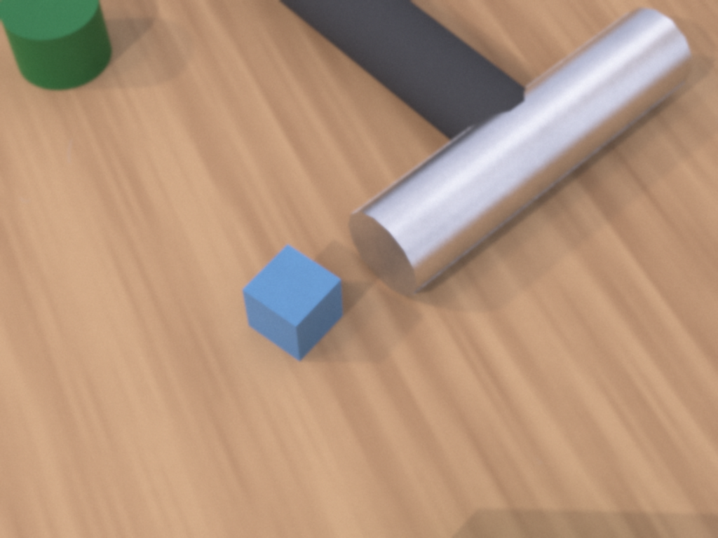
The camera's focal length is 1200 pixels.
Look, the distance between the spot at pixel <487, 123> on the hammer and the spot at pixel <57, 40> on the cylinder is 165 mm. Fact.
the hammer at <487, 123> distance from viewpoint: 418 mm.
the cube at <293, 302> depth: 389 mm.
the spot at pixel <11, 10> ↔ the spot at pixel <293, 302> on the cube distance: 170 mm.
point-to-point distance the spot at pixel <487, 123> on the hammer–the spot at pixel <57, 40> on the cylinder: 165 mm.
